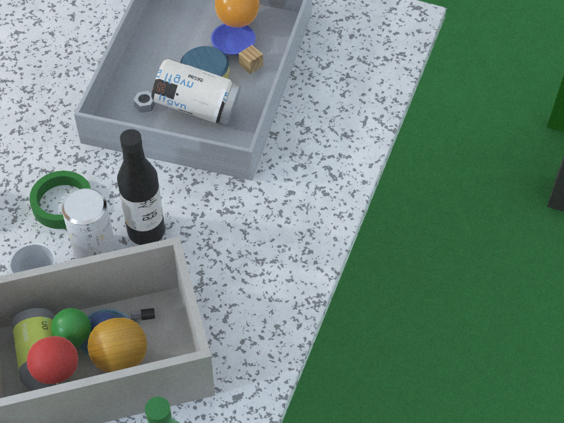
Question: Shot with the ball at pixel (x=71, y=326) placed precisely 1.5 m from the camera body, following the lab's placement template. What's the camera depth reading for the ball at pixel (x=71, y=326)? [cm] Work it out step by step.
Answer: Depth ≈ 150.0 cm, as given
So the depth is 150.0 cm.
